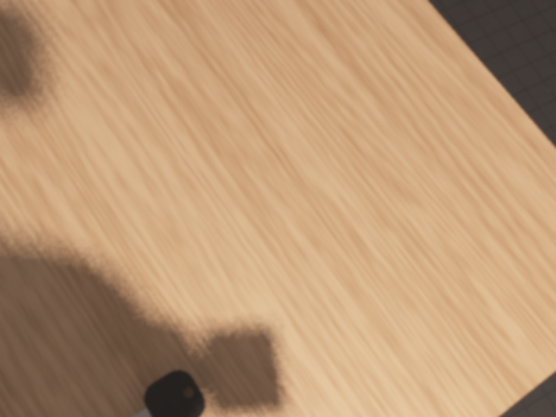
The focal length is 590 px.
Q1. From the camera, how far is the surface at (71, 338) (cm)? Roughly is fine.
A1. 23

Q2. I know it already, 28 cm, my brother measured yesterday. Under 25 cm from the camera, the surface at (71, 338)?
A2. no

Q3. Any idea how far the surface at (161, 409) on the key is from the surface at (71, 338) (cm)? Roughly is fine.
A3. 6

